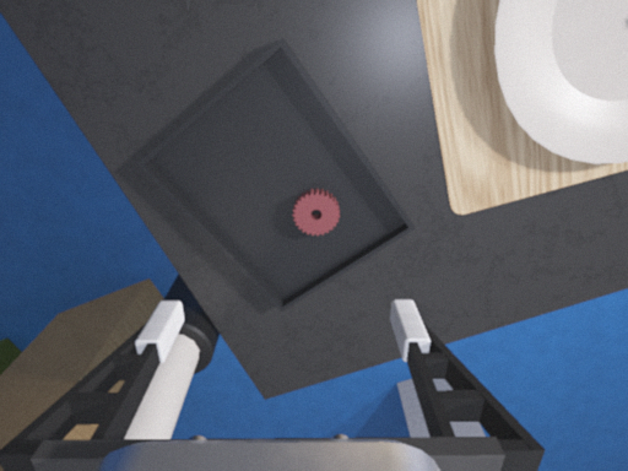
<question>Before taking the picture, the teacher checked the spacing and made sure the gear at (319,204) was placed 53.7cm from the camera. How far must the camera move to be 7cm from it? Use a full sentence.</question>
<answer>Going by the figure you gave, it's 46.7cm.</answer>
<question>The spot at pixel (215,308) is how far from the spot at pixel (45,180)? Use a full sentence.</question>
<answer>The direct distance between the spot at pixel (45,180) and the spot at pixel (215,308) works out to 131.1cm.</answer>
